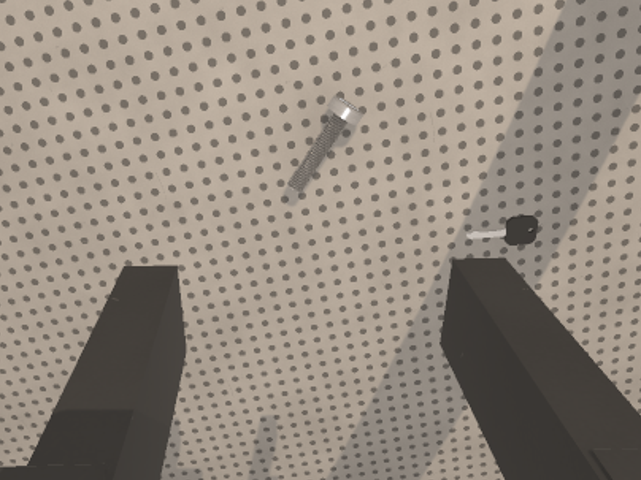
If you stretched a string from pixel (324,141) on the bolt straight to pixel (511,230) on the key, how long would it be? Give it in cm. 15.7
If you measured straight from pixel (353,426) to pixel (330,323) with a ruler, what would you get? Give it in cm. 11.5
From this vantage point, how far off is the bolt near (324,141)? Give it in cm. 35.1
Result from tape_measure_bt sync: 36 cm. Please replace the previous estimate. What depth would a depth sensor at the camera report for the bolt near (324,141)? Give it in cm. 36
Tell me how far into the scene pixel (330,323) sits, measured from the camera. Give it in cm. 44.5
